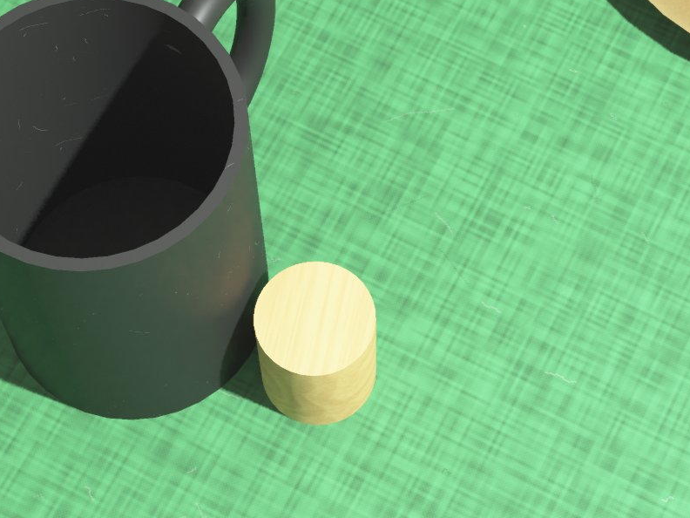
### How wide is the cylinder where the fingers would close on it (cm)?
2.9 cm

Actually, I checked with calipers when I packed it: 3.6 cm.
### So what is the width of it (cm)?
3.6 cm

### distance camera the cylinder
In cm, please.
63.3 cm

